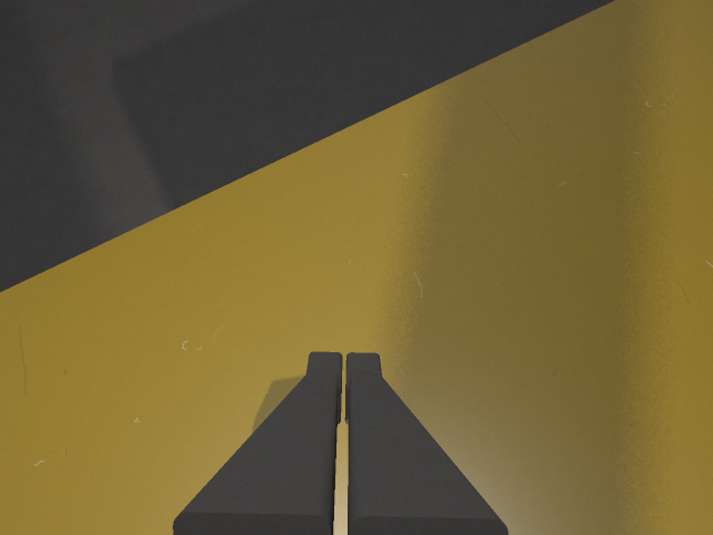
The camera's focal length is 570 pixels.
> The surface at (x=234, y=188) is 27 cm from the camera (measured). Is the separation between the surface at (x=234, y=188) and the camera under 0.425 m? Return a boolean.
true
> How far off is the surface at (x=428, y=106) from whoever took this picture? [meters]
approx. 0.287 m
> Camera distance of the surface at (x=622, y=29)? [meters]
approx. 0.303 m
